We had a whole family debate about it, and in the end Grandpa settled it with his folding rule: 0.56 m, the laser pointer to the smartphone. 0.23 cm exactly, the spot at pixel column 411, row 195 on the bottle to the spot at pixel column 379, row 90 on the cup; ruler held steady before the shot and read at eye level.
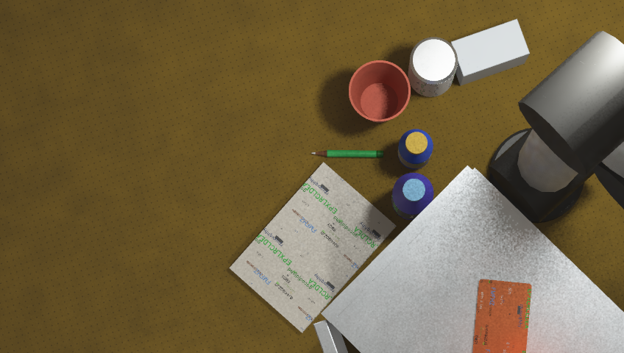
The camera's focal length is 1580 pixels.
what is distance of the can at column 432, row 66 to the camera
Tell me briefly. The can at column 432, row 66 sits about 2.18 m away.
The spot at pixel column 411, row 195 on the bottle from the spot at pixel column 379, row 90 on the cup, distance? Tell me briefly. That 0.23 cm doesn't fit this picture. I'd estimate 0.23 m.
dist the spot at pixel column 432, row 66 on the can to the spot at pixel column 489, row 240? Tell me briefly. It comes to 0.59 m.
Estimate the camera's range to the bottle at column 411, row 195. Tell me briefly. It's about 2.12 m away.
